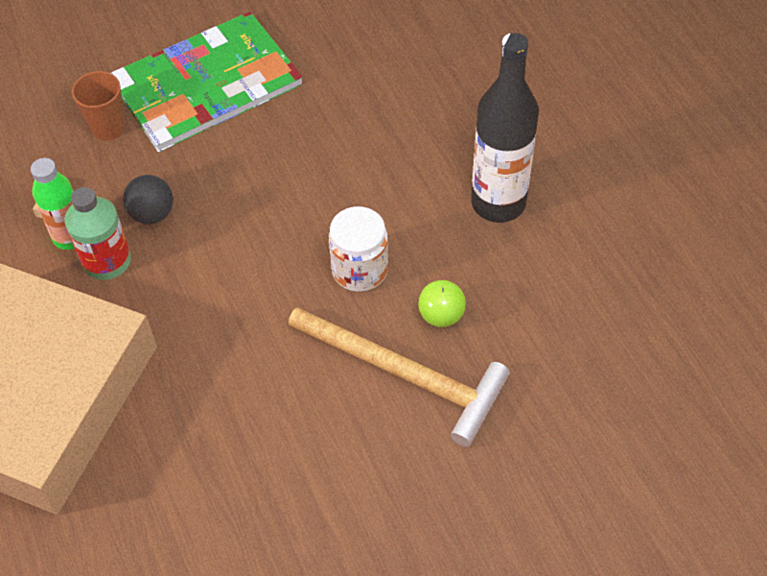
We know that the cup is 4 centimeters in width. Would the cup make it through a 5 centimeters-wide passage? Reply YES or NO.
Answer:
YES
